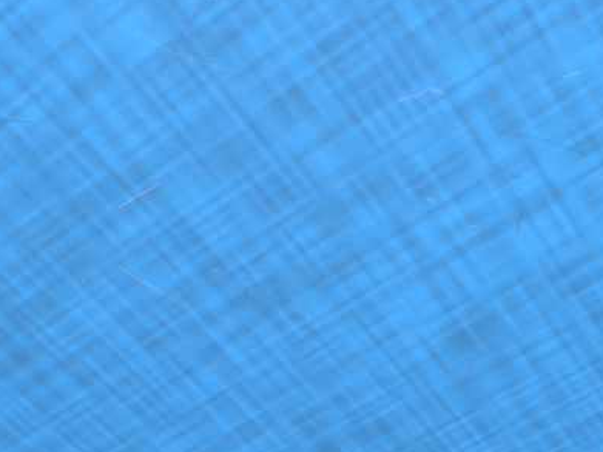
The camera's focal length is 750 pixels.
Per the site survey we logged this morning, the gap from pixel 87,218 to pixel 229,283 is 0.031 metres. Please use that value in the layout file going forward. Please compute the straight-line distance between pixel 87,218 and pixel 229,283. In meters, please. 0.031 metres
